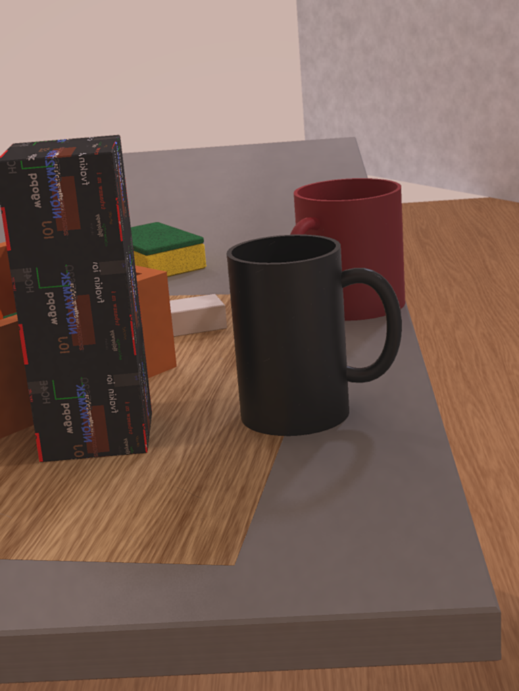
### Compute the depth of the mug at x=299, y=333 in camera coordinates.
70.8 centimeters

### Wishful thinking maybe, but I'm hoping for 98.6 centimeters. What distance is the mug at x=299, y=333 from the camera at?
70.8 centimeters

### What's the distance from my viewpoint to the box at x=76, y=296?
68.6 centimeters

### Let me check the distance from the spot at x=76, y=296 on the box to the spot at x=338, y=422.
18.7 centimeters

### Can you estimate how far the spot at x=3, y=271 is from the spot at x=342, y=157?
78.8 centimeters

